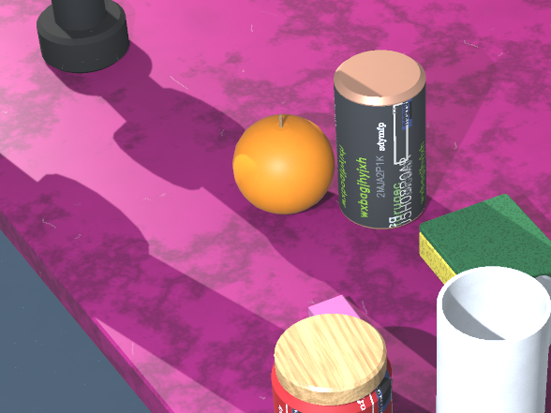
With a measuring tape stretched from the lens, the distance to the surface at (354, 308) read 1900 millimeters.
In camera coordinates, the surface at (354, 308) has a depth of 1900 millimeters.
